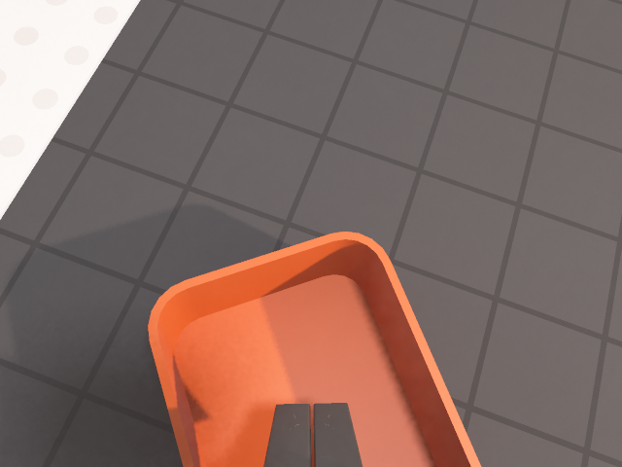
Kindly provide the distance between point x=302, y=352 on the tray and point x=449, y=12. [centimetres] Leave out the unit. 17.6
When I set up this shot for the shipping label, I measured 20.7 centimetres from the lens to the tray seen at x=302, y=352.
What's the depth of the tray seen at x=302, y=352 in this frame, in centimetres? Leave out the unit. 20.7
